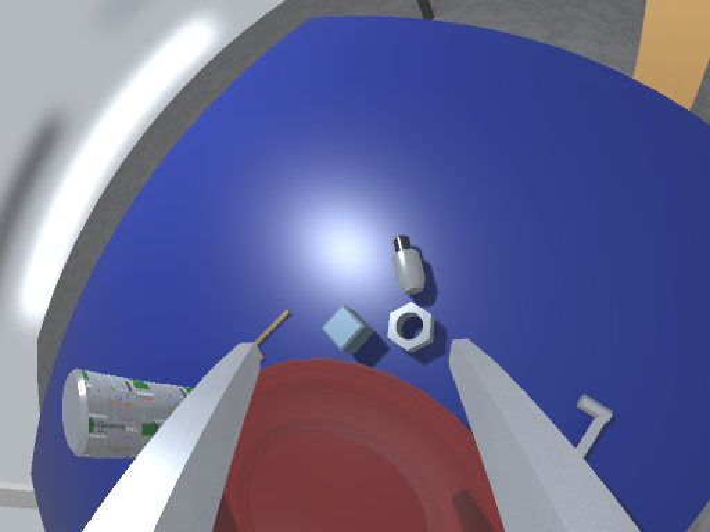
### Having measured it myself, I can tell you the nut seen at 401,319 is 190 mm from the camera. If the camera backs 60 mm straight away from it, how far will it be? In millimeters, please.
250 mm

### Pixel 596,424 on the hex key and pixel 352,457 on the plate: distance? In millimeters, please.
152 mm

